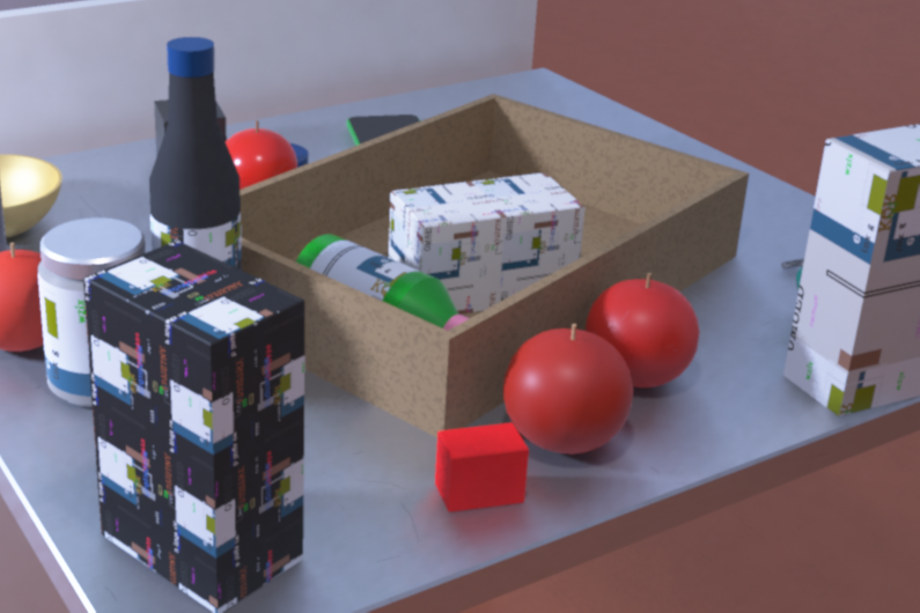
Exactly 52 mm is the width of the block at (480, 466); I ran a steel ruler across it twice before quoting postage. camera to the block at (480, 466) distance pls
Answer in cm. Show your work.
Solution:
Real size = 5.2 cm (from the question)
Edges: (435, 472), (527, 462)
Apparent size = sqrt((527 - 435)^2 + (472 - 462)^2) = 93 px
Focal length ≈ 1390 px
Distance = focal length * real size / apparent size = 1390 * 5.2 / 93 = 77.7 cm
